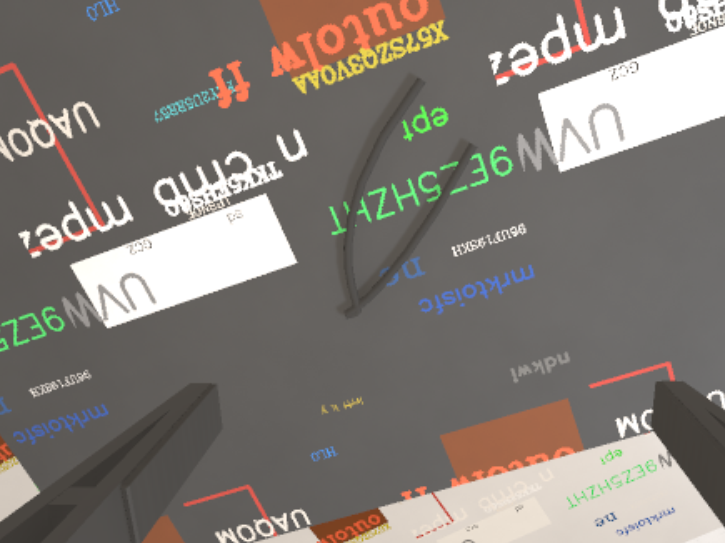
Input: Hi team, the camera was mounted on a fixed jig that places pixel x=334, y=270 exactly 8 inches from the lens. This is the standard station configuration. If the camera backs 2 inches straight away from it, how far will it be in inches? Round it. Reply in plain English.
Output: That would be 10 inches.
